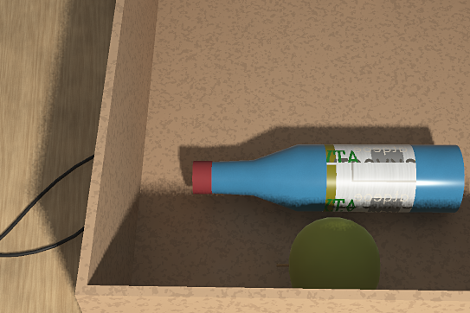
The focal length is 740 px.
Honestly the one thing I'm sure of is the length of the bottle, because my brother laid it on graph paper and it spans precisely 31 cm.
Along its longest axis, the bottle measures 31 cm.
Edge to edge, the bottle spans 7.8 cm.
